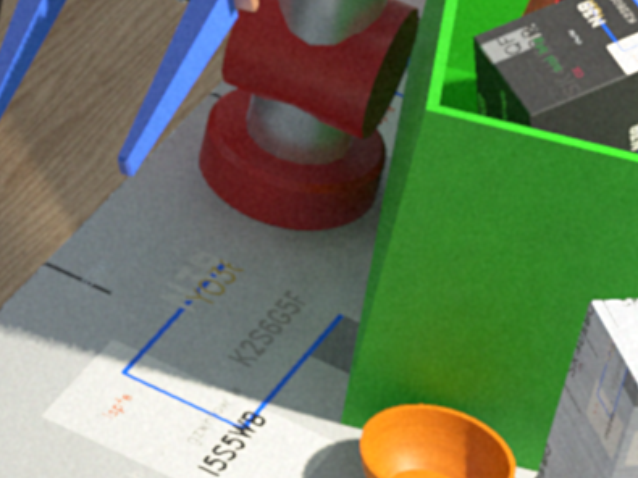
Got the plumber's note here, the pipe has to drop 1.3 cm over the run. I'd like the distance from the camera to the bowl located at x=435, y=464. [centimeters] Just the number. 286
